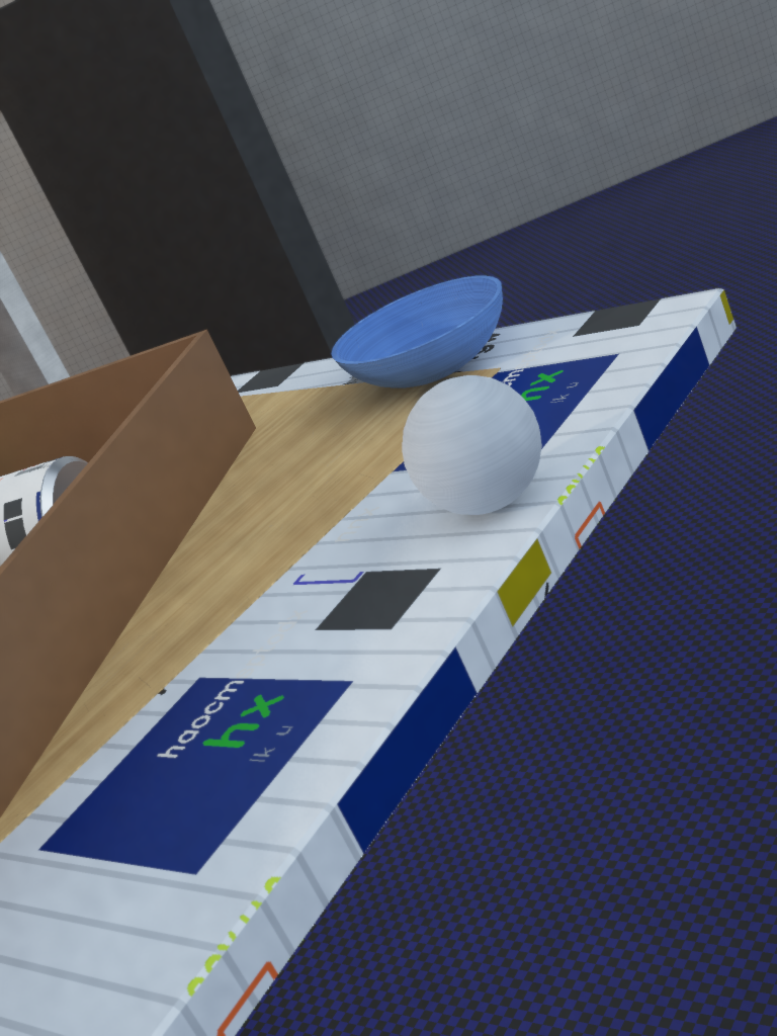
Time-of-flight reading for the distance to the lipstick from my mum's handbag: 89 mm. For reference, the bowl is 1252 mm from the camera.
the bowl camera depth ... 1252 mm
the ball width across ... 90 mm
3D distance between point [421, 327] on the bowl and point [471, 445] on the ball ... 424 mm
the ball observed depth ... 850 mm
